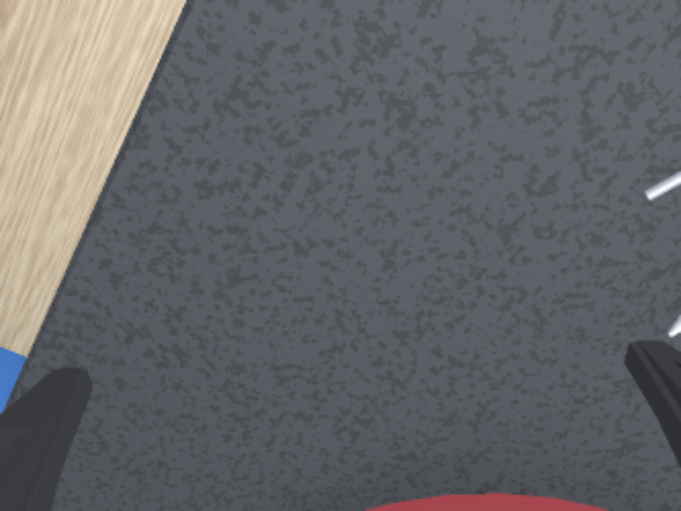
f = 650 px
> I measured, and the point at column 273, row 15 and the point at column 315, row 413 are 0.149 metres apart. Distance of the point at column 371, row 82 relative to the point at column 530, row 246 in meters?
About 0.076 metres
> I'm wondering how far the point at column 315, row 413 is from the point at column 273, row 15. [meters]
0.149 metres
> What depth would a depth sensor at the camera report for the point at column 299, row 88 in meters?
About 0.184 metres
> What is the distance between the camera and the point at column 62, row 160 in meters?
About 1.088 metres
